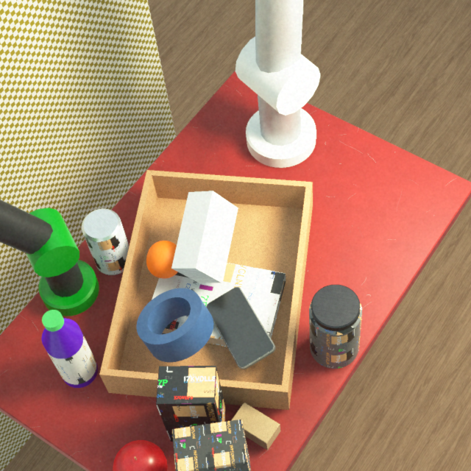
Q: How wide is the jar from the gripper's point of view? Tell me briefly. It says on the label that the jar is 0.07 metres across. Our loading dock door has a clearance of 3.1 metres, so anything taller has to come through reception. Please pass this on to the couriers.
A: 0.07 metres
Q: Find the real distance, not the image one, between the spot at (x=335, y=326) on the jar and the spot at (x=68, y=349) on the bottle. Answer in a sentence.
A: I get 0.36 metres.
